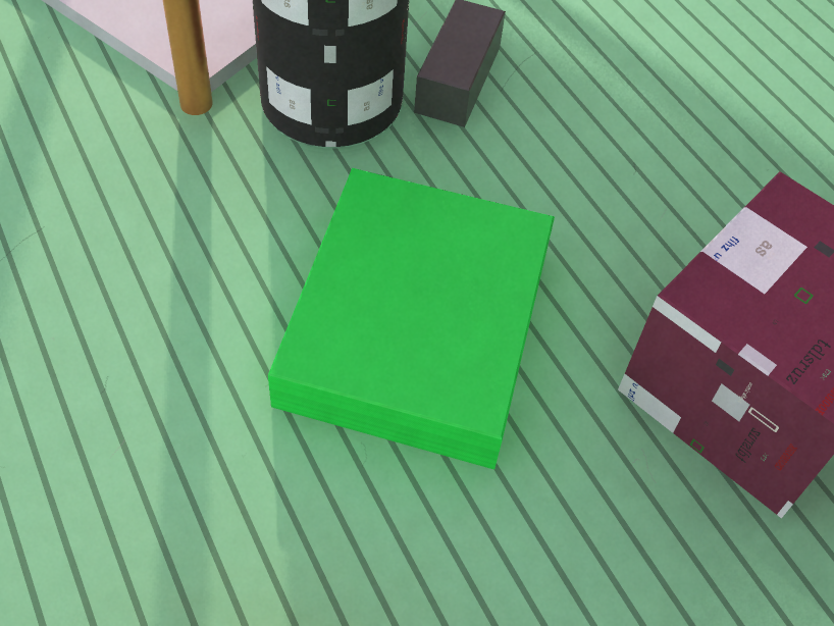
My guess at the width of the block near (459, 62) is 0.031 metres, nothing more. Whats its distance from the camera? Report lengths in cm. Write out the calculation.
Real size ≈ 2.9 cm
Edge pixels: (430, 49), (488, 74)
Size in the image = sqrt((488 - 430)^2 + (74 - 49)^2) = 63 px
Focal length ≈ 1060 px
Distance from the camera = focal length * real size / size in the image = 1060 * 2.9 / 63 = 48.8 cm
